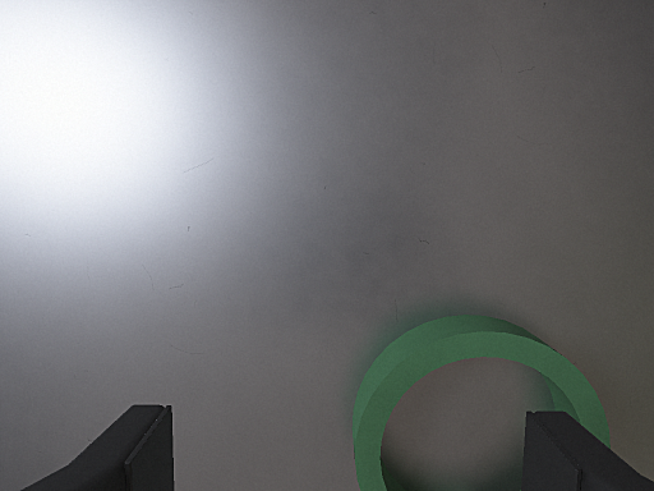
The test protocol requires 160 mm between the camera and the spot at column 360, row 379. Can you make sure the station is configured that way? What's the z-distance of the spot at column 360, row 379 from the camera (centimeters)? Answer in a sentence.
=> The depth is 20.8 cm.
